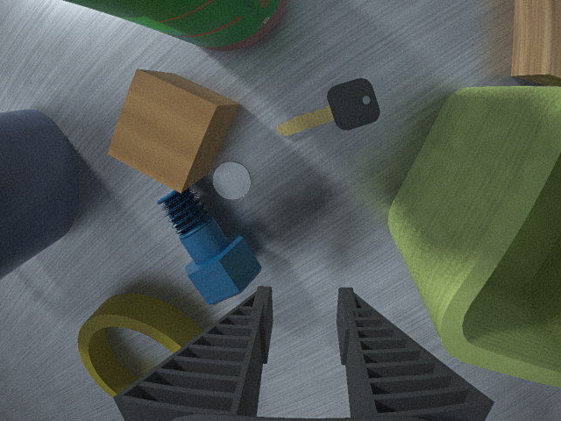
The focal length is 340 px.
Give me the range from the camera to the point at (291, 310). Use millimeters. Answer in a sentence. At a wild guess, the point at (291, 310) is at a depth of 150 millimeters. The point at (291, 310) sits about 186 millimeters away.
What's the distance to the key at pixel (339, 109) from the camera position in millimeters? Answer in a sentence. The depth is 146 millimeters.
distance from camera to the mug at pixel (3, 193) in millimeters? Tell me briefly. Somewhere near 119 millimeters.
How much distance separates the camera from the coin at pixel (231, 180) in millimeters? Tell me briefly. Estimated at 164 millimeters.
